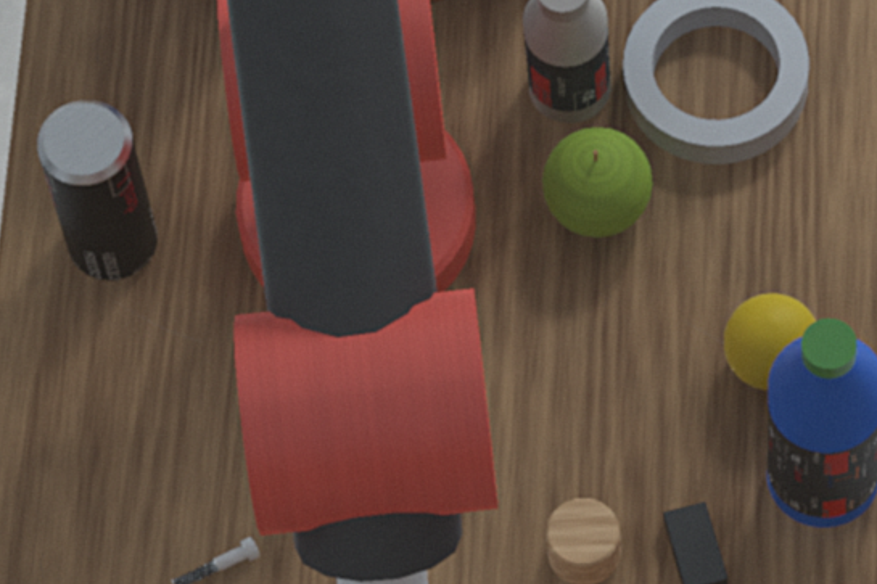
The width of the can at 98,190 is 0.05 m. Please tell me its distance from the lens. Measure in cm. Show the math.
Physical span ≈ 5.0 cm, as given
Edge pixels: (54, 203), (142, 178)
Span in the image = √((142 - 54)² + (203 - 178)²) = 91 px
Focal length ≈ 4600 px
Distance = focal length · physical span / span in the image = 4600 · 5.0 / 91 = 252.7 cm
